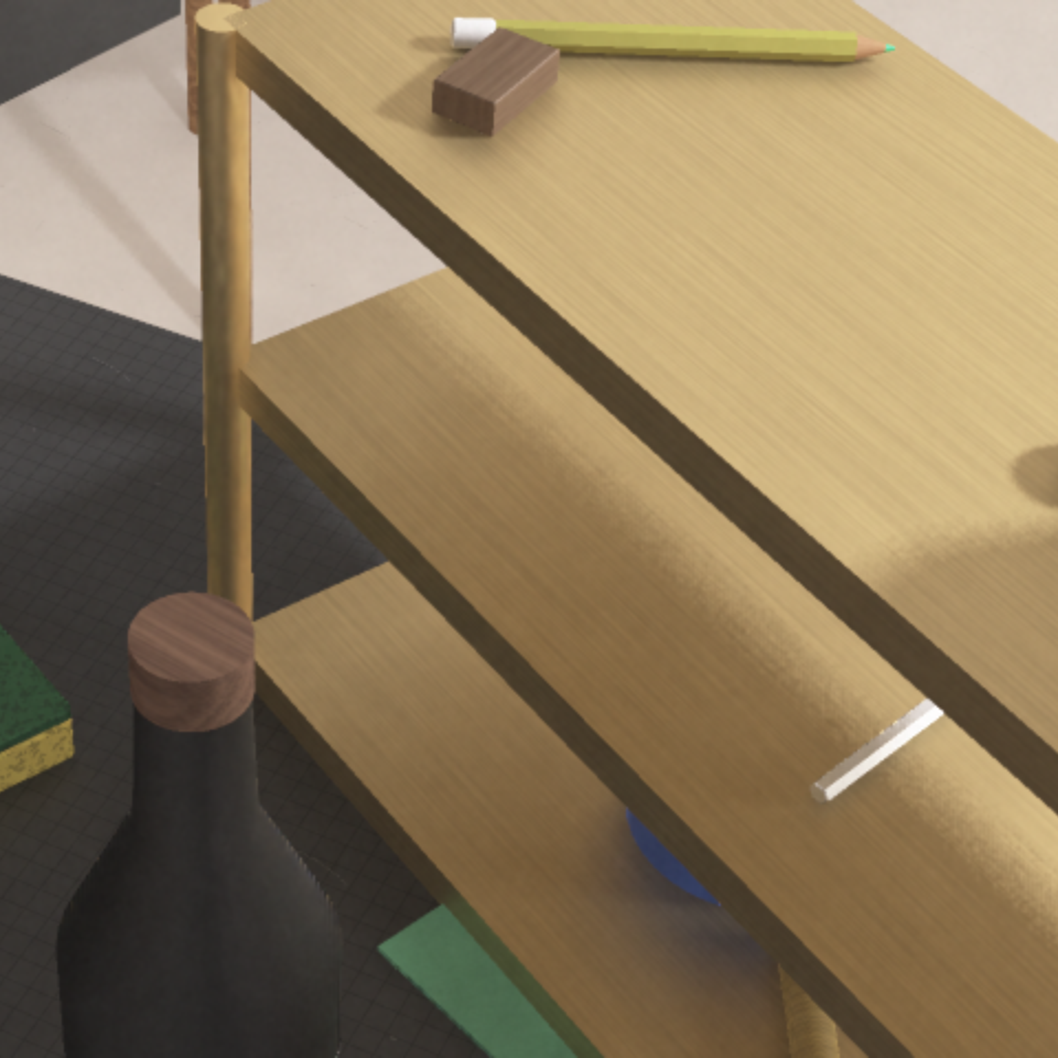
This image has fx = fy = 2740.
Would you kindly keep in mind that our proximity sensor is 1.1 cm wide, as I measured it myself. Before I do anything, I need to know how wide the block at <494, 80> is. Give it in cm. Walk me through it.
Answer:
Depth ≈ 82.0 cm
Endpoints: (470, 51), (521, 111)
Size in pixels = √((521 - 470)² + (111 - 51)²) = 79 px
Real size = depth × size in pixels / focal length = 82.0 × 79 / 2740 = 2.4 cm
